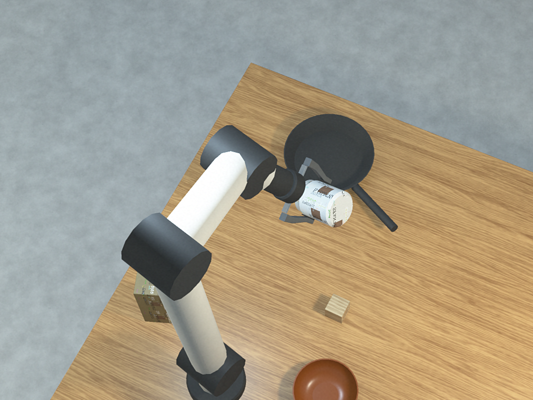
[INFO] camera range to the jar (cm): 238
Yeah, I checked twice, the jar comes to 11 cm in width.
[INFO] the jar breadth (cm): 11
